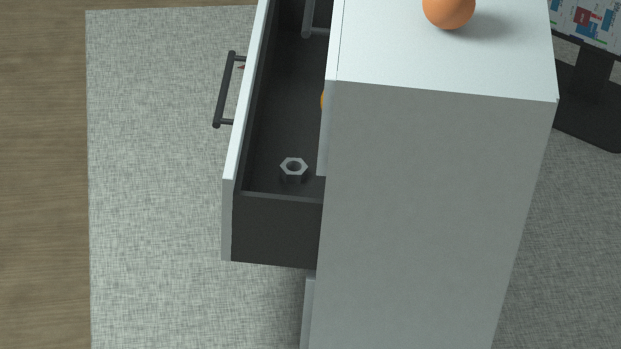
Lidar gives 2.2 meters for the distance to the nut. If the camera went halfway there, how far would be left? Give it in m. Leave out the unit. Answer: 1.1
